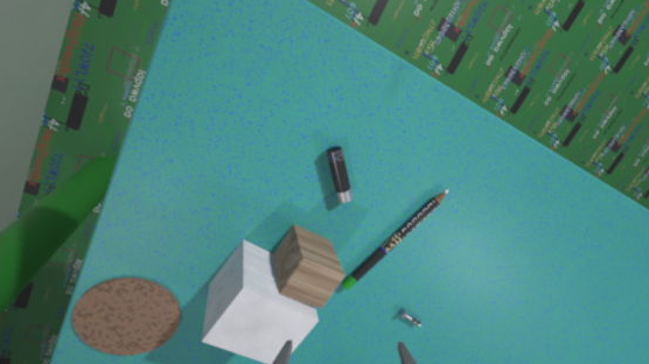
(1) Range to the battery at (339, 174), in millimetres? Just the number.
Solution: 298
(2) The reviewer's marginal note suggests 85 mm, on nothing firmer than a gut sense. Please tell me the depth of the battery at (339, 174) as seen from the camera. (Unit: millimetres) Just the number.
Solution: 298
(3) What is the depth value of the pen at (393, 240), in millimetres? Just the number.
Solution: 344
